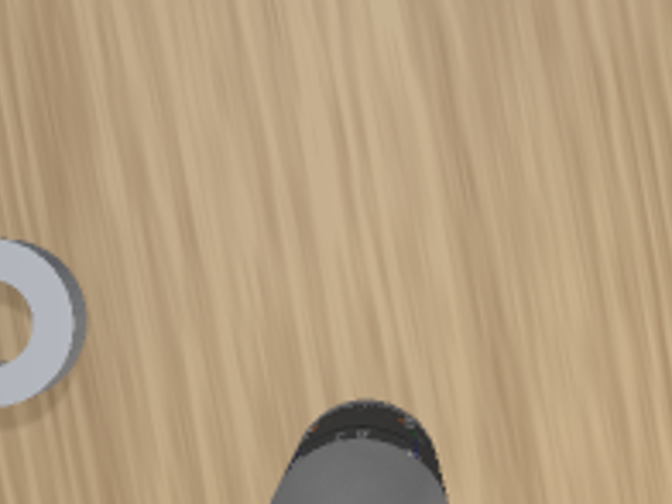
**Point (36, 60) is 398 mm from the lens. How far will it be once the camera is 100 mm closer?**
298 mm

